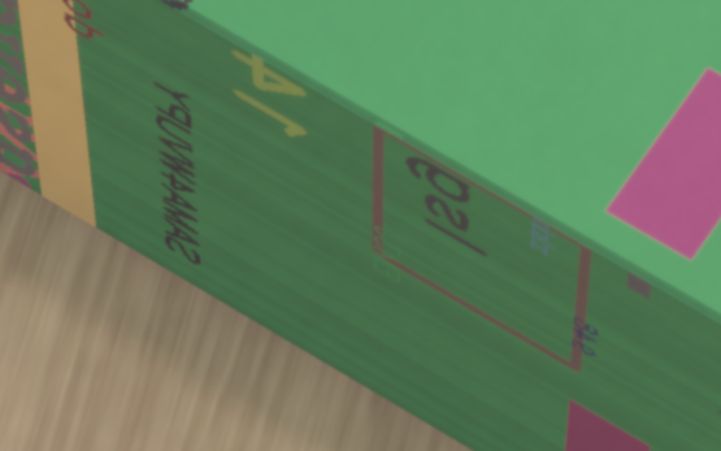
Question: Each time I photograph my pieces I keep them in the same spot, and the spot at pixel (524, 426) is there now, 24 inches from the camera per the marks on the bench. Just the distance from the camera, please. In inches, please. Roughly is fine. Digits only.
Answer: 24

